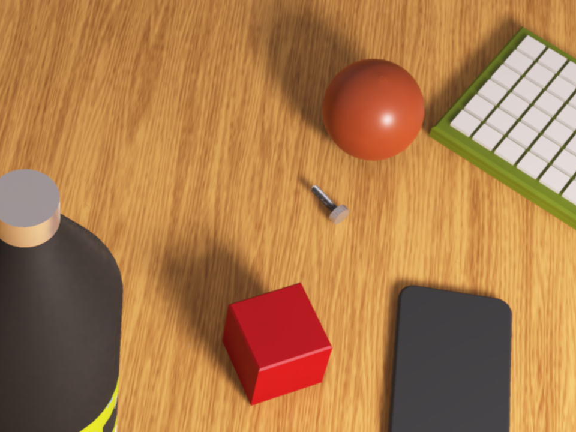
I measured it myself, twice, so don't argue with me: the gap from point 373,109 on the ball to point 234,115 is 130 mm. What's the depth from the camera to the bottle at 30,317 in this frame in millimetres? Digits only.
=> 712
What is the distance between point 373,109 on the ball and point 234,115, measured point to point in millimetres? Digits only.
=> 130
